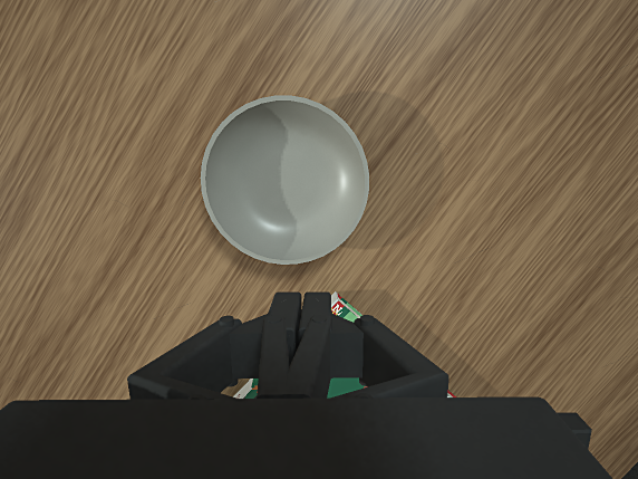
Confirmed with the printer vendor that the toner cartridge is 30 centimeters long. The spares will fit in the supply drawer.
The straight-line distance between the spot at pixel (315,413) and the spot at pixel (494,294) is 26 centimeters.
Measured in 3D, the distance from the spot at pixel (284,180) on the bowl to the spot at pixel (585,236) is 23 centimeters.
